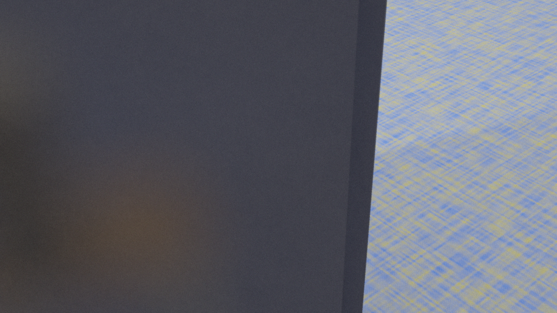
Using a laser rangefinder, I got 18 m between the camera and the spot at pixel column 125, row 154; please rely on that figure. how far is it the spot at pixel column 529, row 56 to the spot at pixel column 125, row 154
Approximately 98.9 centimetres.
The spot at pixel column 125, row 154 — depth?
I think there's been a mix-up: it looks like 18.4 centimetres, not 18 m.
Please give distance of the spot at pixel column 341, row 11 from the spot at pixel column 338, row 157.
Approximately 3.9 centimetres.
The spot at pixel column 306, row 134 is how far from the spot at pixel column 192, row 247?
Approximately 5 centimetres.
